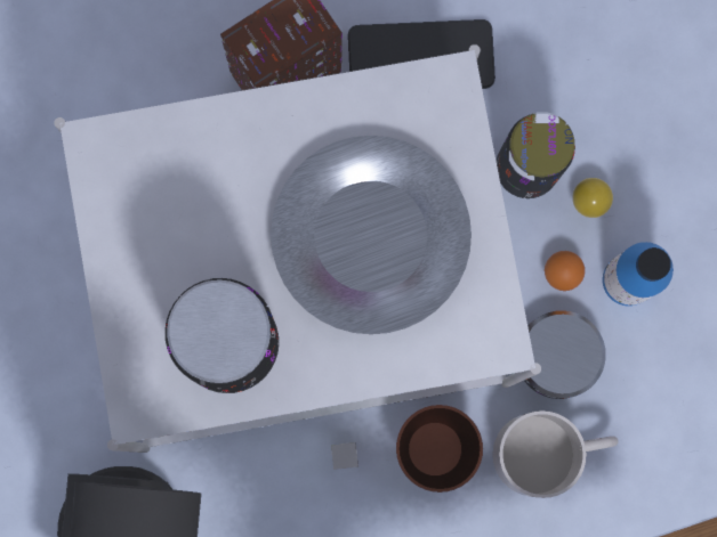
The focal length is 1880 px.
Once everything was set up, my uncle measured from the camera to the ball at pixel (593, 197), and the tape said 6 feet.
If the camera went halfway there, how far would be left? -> That would be 3 feet.
